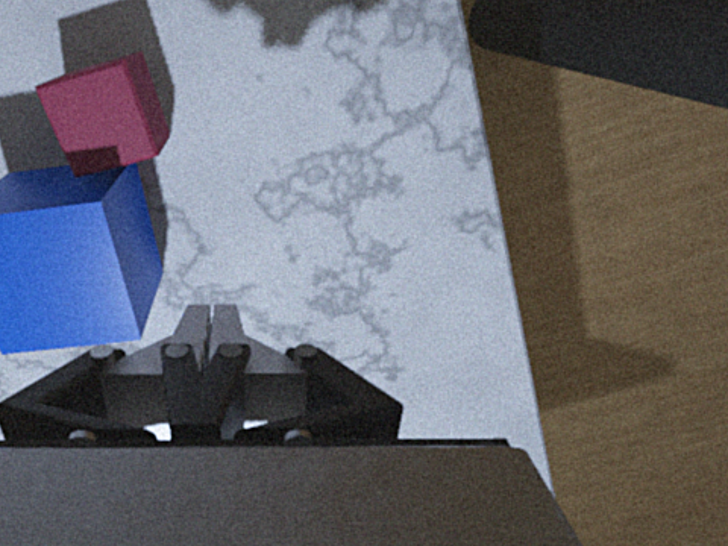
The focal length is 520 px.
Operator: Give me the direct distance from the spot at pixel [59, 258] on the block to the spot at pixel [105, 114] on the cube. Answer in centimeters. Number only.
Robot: 5.3
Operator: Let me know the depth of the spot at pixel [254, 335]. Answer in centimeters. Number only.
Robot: 26.4
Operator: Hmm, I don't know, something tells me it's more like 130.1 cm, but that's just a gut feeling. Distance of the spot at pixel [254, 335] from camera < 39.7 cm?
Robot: Yep
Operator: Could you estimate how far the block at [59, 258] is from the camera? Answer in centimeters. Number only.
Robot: 16.7
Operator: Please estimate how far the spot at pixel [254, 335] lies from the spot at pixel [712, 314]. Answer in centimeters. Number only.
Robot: 117.6
